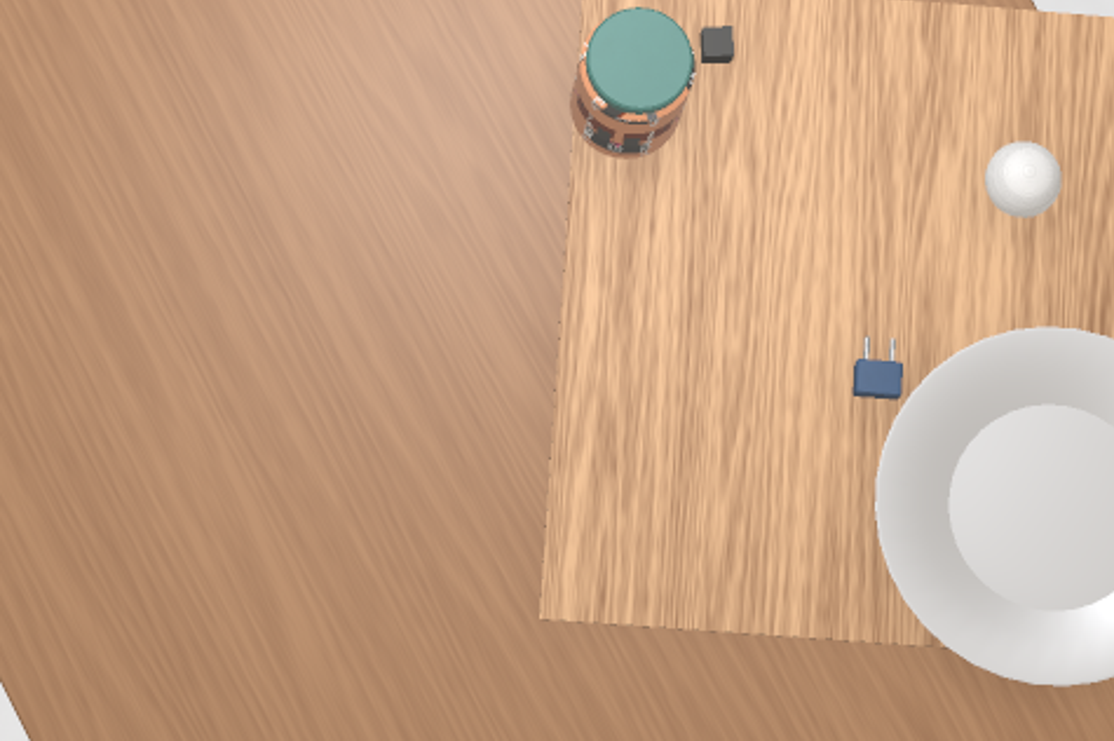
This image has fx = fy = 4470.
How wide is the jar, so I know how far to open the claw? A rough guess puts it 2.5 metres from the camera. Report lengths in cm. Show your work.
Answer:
Depth ≈ 319.2 cm
Edge pixels: (580, 65), (687, 101)
Span in pixels = sqrt((687 - 580)^2 + (101 - 65)^2) = 113 px
Physical span = depth * span in pixels / focal length = 319.2 * 113 / 4470 = 8.1 cm
